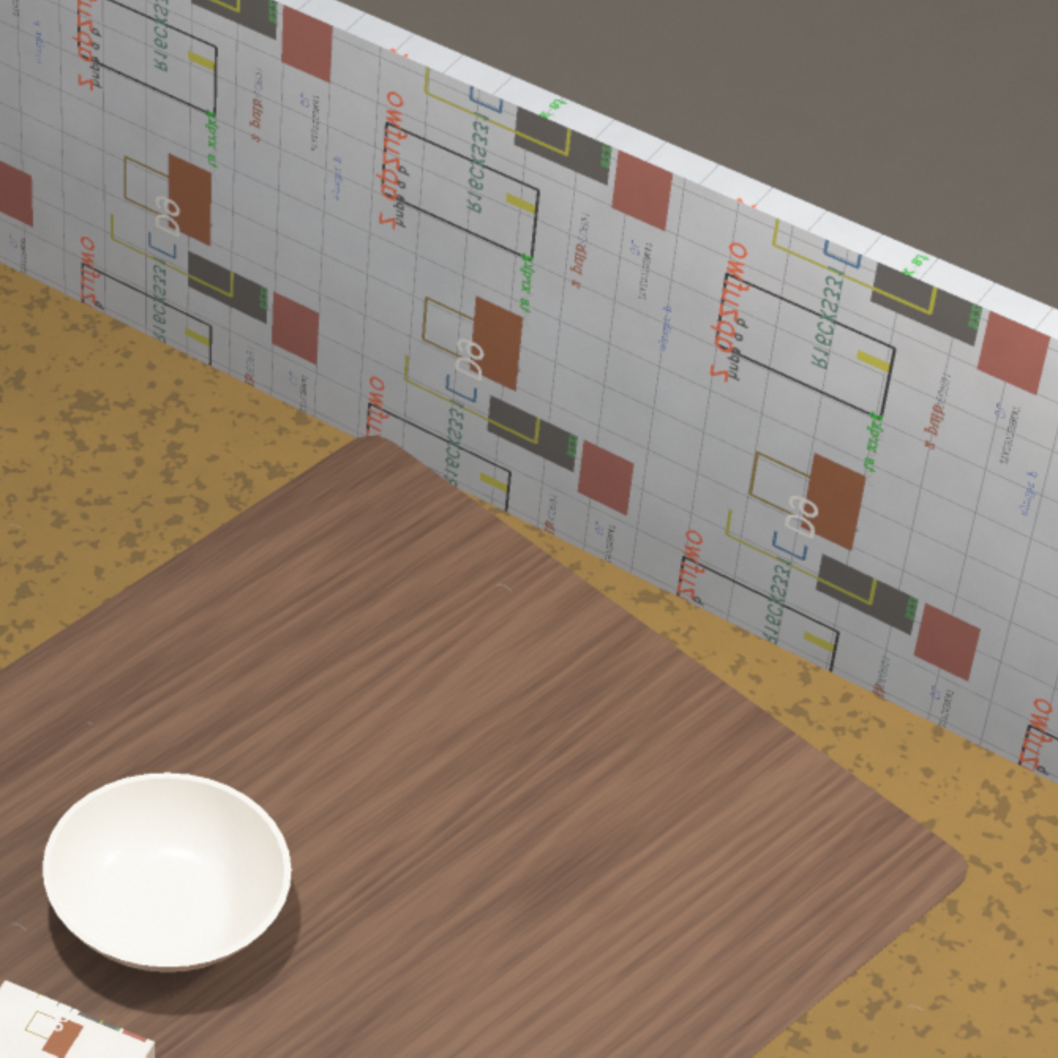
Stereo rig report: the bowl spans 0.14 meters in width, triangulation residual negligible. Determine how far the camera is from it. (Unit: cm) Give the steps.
Real size = 14.0 cm, as given
Opposite edges: (45, 873), (289, 873)
Apparent size = 289 - 45 = 244 px
Focal length ≈ 3580 px
Depth = focal length × real size / apparent size = 3580 × 14.0 / 244 = 205.4 cm
